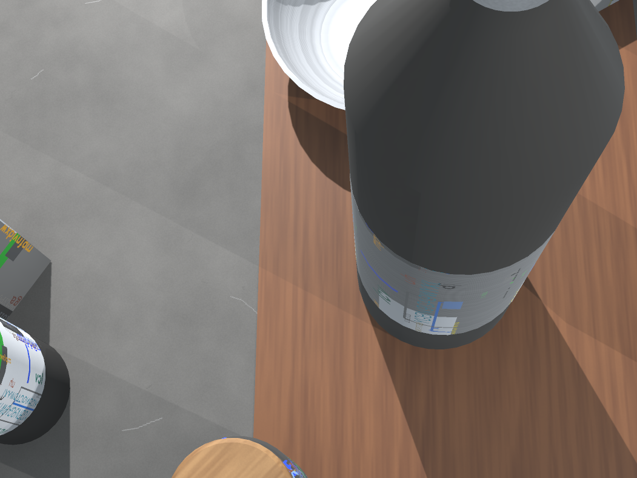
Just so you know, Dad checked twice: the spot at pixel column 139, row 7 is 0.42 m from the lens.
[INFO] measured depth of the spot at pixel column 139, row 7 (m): 0.42
